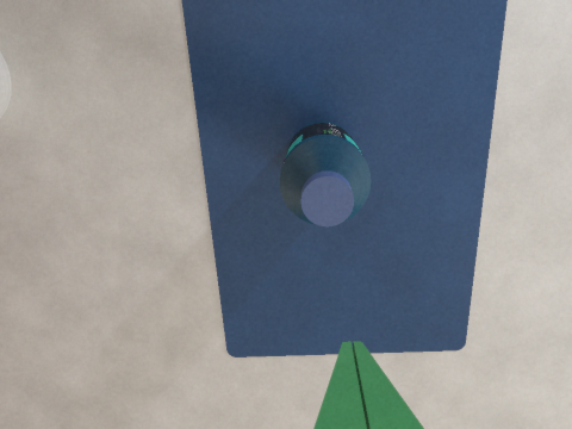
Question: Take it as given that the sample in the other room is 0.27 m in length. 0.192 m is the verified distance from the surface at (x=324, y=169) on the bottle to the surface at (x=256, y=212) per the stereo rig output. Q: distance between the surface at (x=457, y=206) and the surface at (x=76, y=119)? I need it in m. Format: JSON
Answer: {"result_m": 0.451}

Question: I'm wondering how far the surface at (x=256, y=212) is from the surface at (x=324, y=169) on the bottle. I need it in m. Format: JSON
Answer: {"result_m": 0.192}

